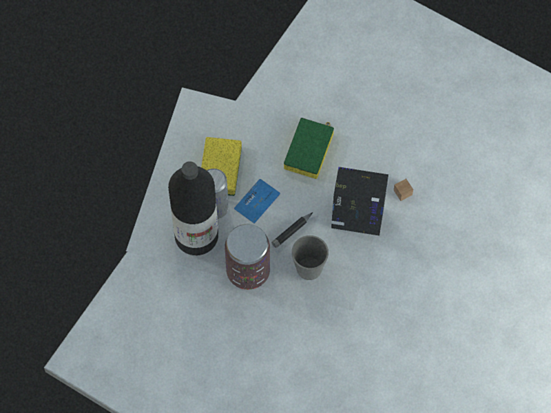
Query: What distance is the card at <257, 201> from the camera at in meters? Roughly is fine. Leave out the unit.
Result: 3.5
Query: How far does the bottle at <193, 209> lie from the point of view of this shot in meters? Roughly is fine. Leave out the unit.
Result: 3.3
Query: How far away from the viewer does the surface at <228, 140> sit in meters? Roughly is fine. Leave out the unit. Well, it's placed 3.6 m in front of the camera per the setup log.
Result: 3.6
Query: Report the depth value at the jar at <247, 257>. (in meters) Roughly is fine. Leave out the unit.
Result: 3.4
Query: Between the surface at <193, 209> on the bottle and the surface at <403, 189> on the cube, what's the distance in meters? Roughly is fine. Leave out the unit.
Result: 0.5
